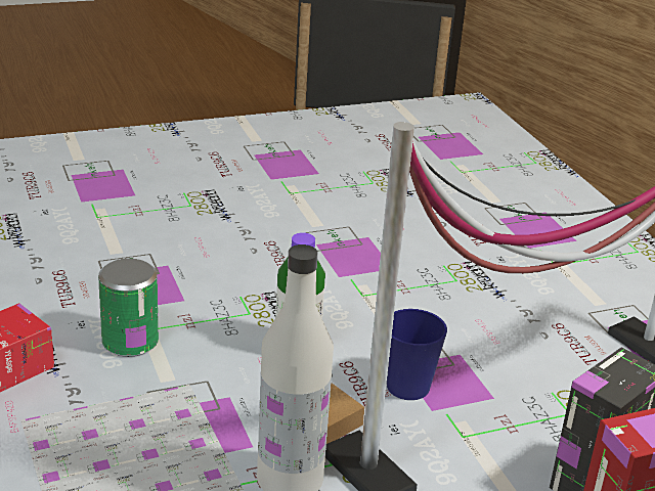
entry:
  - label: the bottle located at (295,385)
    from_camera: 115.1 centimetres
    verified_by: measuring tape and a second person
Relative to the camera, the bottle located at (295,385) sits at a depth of 115.1 centimetres.
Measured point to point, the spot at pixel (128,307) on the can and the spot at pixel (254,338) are 18.7 centimetres apart.
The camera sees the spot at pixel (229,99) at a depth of 443.6 centimetres.
